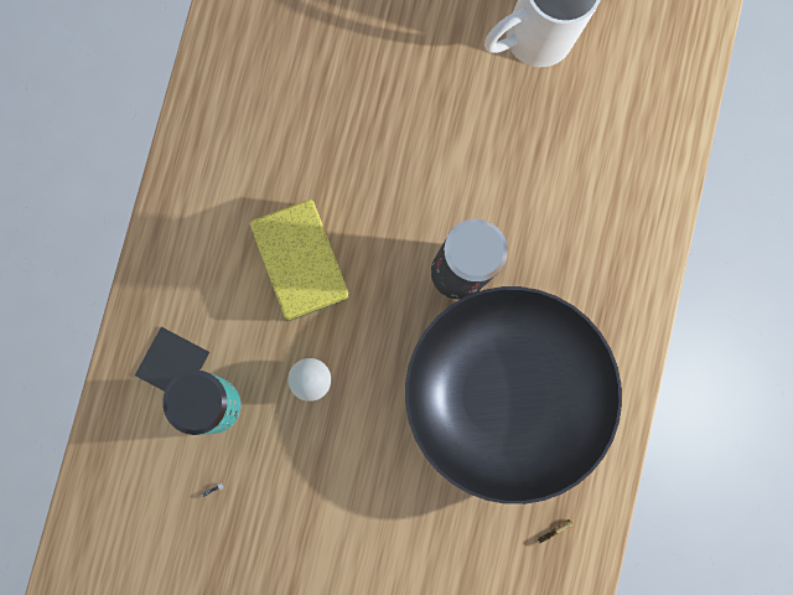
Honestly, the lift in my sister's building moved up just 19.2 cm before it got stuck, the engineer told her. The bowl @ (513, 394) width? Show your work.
Distance from the camera ≈ 94.8 cm
Endpoints: (405, 395), (621, 395)
Size in pixels = 621 − 405 = 216 px
Focal length ≈ 1050 px
Physical size = distance from the camera × size in pixels / focal length = 94.8 × 216 / 1050 = 19.5 cm
